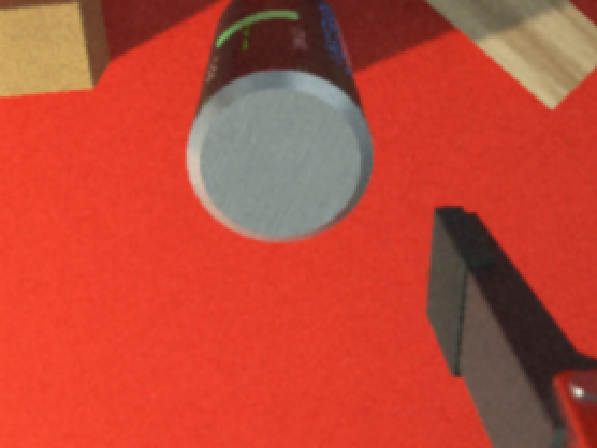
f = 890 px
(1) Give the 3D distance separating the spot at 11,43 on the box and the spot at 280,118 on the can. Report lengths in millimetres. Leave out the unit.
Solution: 141
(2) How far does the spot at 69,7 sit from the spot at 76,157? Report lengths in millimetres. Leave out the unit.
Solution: 85
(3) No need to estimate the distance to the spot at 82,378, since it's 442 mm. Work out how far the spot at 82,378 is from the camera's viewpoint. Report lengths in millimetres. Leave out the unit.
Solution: 442
